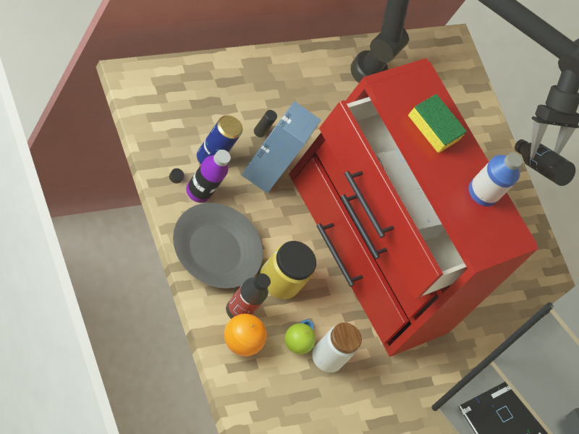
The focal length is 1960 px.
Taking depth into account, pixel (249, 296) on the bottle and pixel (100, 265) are 1.08 m apart.
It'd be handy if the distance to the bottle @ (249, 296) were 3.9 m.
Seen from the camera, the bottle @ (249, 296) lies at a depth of 3.74 m.
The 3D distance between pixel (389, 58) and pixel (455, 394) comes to 0.72 m.
